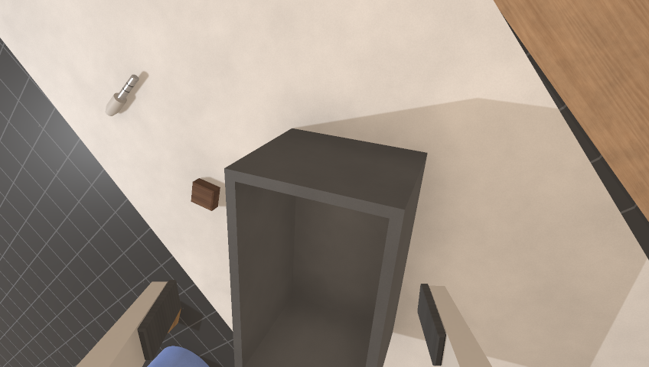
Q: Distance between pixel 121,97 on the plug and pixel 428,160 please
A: 0.27 m
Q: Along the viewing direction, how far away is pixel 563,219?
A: 0.25 m
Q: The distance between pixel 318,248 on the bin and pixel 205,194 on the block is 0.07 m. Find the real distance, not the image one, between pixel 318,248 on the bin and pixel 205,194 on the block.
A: 0.07 m
